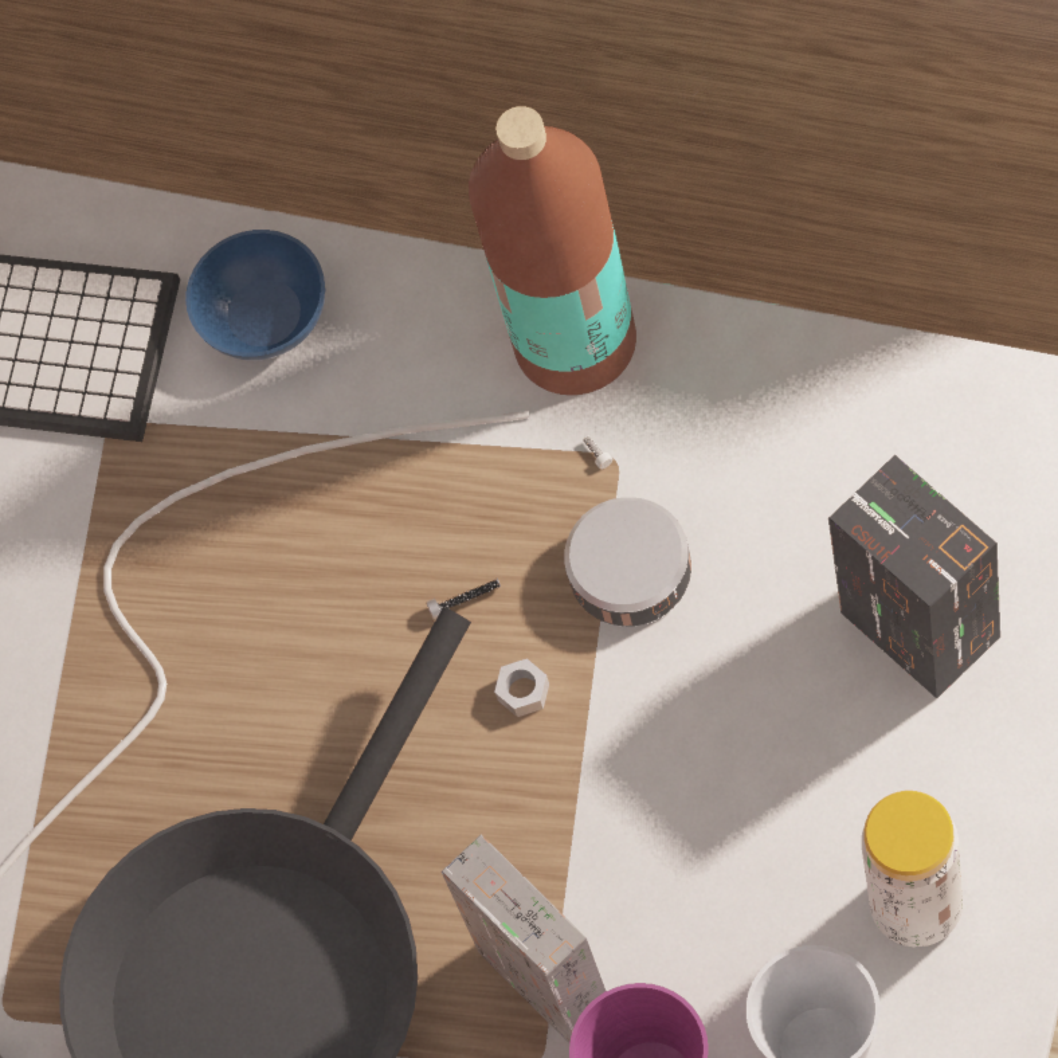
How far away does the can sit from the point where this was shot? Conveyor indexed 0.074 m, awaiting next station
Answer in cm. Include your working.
Real span: about 8.3 cm
Opposite edges: (569, 576), (687, 547)
Span in pixels = sqrt((687 - 569)^2 + (576 - 547)^2) = 122 px
Focal length: about 3920 px
Depth = focal length * real span / span in pixels = 3920 * 8.3 / 122 = 266.7 cm
